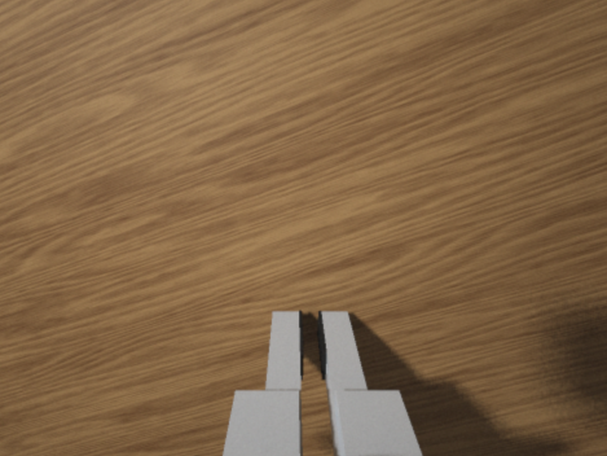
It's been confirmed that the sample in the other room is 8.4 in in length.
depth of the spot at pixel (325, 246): 6.6 in.
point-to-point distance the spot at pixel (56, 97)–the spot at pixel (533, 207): 9.7 in.
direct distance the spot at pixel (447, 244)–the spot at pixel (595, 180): 2.8 in.
